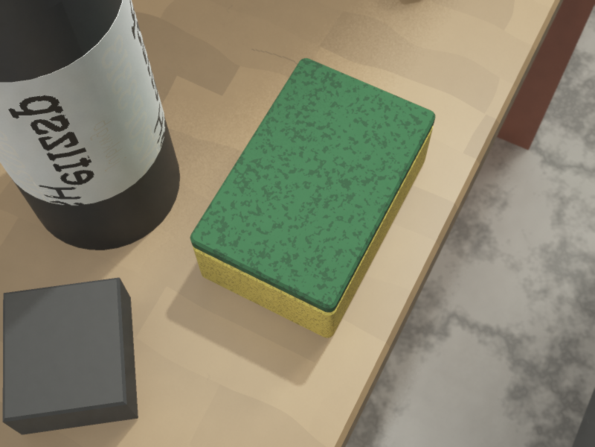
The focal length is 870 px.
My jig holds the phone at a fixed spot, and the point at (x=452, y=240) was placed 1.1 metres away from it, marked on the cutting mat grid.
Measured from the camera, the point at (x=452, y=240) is 1.1 metres away.
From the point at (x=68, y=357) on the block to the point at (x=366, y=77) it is 0.145 metres.
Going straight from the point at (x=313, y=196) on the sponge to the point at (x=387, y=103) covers 0.04 metres.
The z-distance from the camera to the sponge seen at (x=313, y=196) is 0.263 metres.
